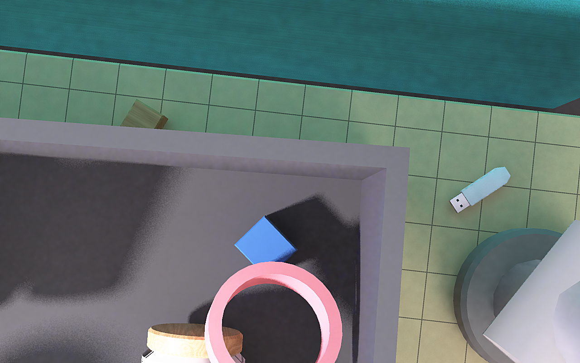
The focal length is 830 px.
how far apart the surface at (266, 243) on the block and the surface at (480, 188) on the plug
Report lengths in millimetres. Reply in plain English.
The distance is about 177 mm.

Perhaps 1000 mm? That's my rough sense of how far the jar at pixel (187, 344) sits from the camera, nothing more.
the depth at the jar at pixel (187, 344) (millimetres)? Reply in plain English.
It's 581 mm away.

